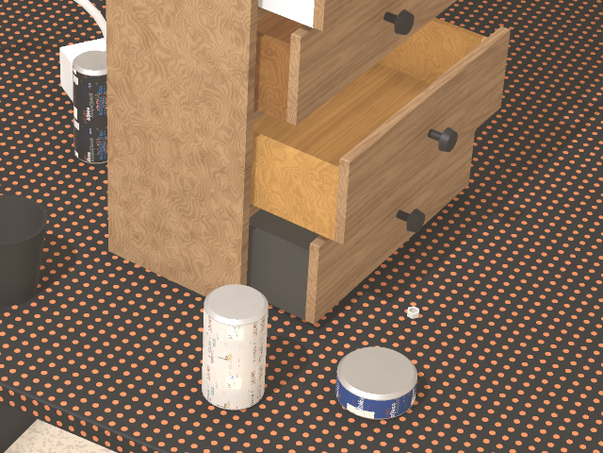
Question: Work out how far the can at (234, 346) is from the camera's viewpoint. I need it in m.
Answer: 2.1

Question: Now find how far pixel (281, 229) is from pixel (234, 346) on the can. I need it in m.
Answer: 0.32

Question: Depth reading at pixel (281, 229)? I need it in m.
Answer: 2.39

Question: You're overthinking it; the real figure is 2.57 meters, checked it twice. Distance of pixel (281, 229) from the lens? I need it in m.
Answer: 2.57

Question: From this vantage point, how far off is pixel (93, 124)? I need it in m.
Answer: 2.65

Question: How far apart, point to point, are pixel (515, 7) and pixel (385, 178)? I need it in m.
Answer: 0.79

